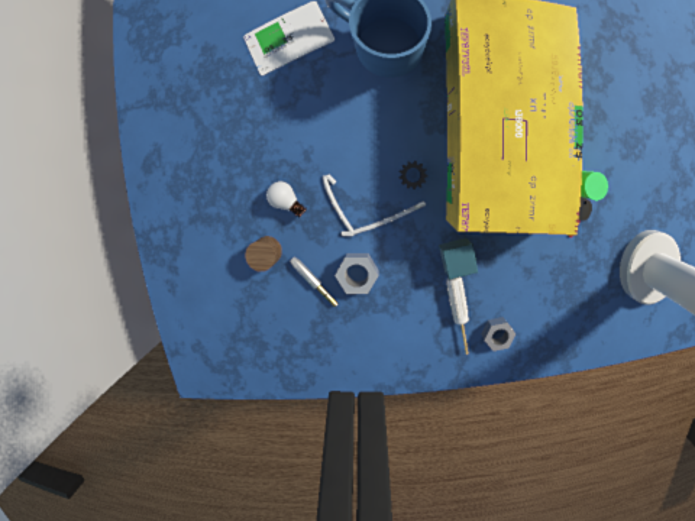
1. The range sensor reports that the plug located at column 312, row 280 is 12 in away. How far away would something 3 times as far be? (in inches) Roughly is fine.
36 in.
